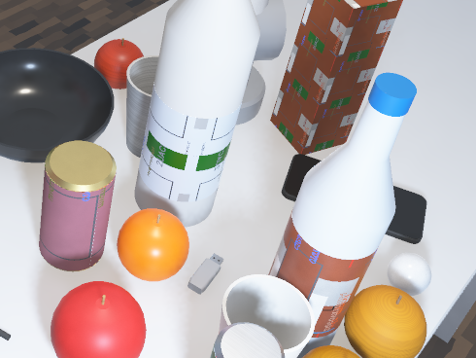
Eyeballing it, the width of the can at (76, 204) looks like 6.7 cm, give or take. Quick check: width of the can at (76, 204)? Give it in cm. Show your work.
Depth ≈ 74.8 cm
Edges: (42, 203), (110, 209)
Apparent span = √((110 - 42)² + (209 - 203)²) = 68 px
Focal length ≈ 810 px
True span = depth × apparent span / focal length = 74.8 × 68 / 810 = 6.3 cm
